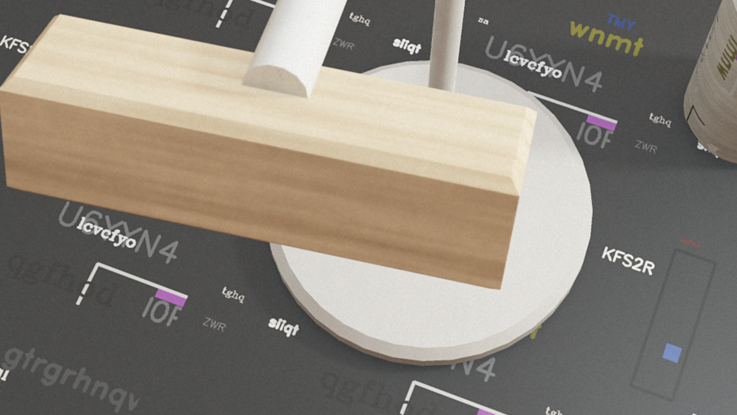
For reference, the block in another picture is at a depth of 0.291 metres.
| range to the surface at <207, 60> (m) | 0.249 |
